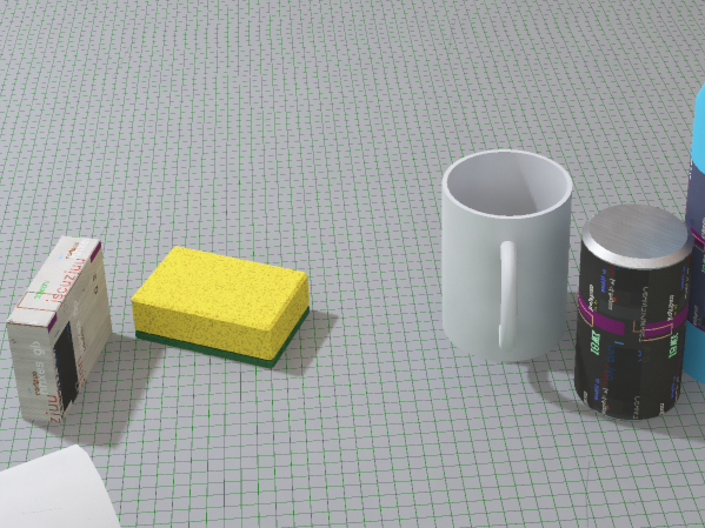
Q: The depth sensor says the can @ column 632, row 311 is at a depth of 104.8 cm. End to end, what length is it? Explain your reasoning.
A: Depth ≈ 104.8 cm, as given
Edge pixels: (623, 420), (640, 205)
Apparent span = √((640 - 623)² + (420 - 205)²) = 216 px
Focal length ≈ 1490 px
Actual span = depth × apparent span / focal length = 104.8 × 216 / 1490 = 15.2 cm
